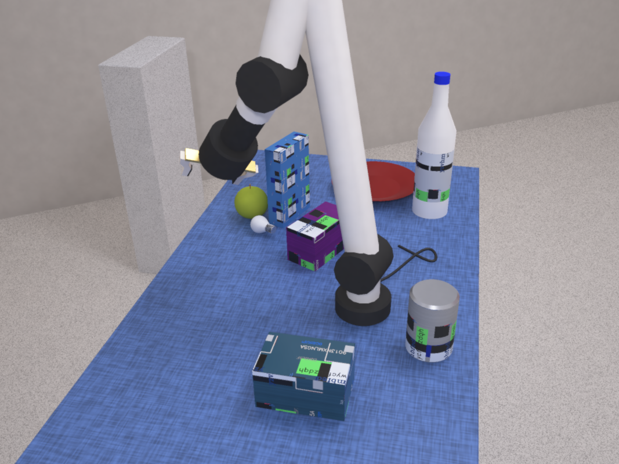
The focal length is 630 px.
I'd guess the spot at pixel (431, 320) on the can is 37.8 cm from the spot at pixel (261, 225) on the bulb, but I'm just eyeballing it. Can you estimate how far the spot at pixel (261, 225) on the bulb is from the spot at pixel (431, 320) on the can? Around 47.4 cm.
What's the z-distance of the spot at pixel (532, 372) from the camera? Around 223 cm.
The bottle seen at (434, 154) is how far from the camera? Around 125.7 cm.
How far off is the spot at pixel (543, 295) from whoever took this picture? Around 261.2 cm.
